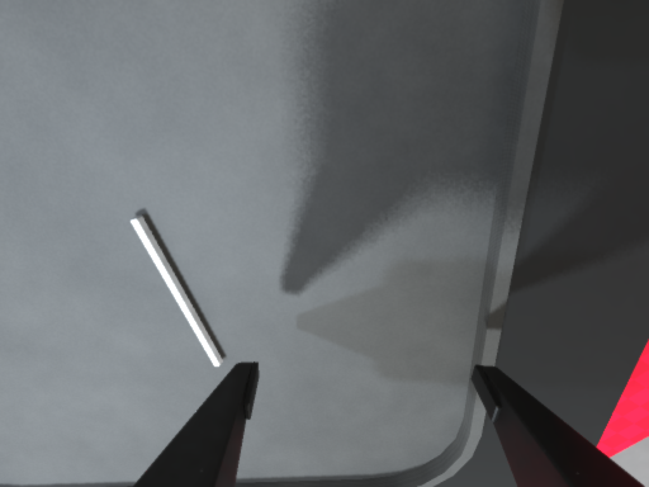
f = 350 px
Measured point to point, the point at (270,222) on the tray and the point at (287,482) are 13.8 cm apart.
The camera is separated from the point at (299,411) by 14.6 cm.
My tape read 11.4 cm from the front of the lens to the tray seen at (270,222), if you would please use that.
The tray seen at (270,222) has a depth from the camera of 11.4 cm.
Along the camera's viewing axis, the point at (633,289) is 12.7 cm out.
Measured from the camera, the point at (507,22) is 8.7 cm away.
